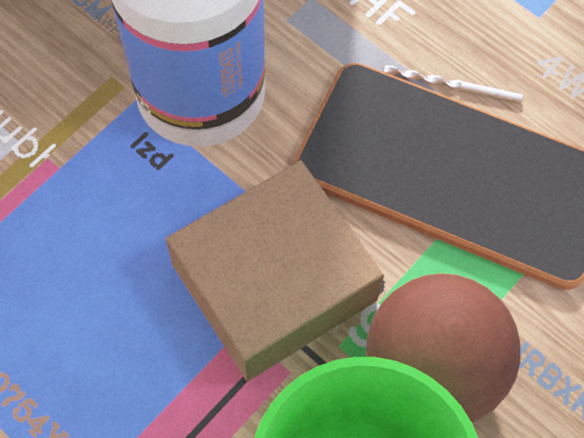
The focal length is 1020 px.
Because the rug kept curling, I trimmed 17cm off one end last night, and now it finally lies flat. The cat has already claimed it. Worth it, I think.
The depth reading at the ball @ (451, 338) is 38.7cm.
